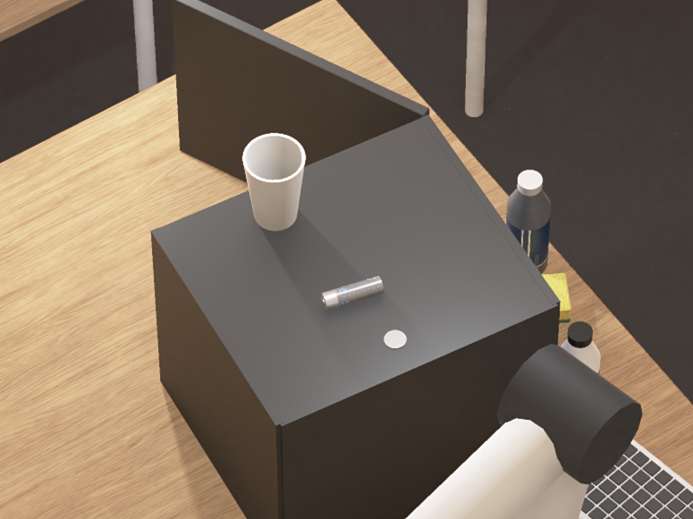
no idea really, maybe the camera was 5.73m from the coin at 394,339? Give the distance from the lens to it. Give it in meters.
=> That's 4.92 metres.
